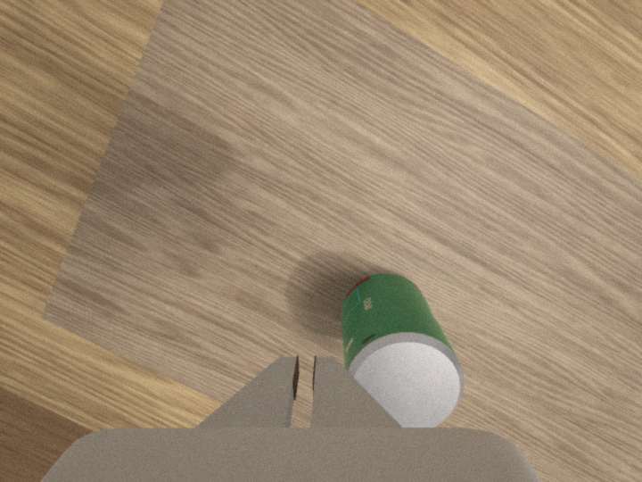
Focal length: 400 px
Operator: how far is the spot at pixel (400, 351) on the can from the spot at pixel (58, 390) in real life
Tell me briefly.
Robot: Somewhere around 34.2 cm.
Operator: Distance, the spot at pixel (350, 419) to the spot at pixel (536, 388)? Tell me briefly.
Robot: approx 33.4 cm
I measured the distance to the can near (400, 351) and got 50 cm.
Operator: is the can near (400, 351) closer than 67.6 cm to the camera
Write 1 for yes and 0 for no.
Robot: 1
